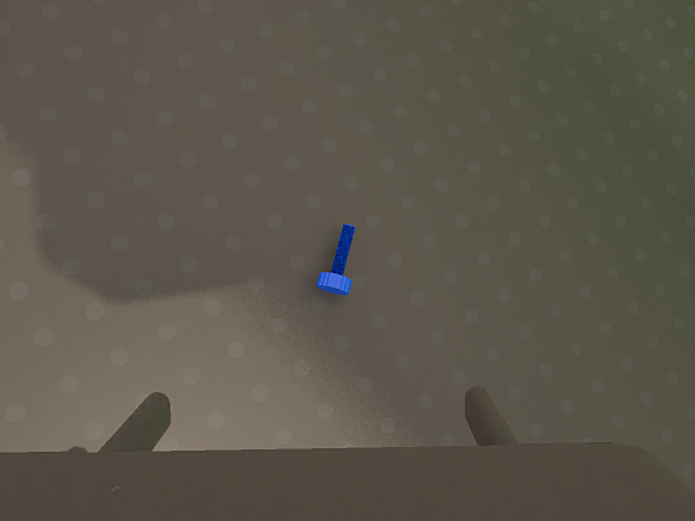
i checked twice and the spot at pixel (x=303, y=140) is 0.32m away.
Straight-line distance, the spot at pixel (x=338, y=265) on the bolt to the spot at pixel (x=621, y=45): 0.255m.
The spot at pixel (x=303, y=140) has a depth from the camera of 0.32m.
